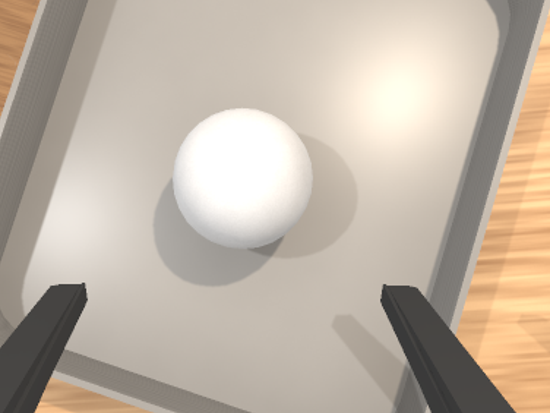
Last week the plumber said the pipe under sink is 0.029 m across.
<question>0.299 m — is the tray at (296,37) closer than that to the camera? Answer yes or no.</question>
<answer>yes</answer>
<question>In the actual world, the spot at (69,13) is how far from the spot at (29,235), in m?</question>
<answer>roughly 0.112 m</answer>
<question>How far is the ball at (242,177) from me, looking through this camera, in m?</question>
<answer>roughly 0.187 m</answer>
